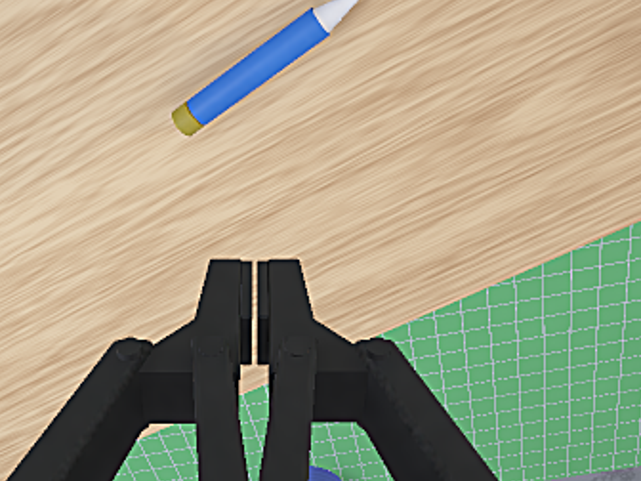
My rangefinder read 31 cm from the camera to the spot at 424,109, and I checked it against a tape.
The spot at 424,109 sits 31 cm from the camera.
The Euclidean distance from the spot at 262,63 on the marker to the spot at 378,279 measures 15 cm.
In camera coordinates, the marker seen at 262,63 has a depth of 28 cm.
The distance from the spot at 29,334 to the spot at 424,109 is 25 cm.
